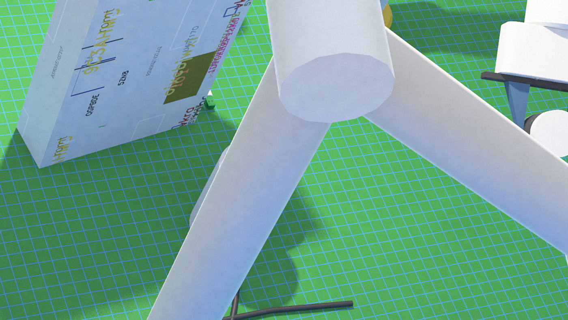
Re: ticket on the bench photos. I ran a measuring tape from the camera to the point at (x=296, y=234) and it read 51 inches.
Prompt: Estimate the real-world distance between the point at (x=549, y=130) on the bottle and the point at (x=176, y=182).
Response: 13 inches

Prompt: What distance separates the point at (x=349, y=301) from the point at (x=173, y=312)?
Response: 15 inches

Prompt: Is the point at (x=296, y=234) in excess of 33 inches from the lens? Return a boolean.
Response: true

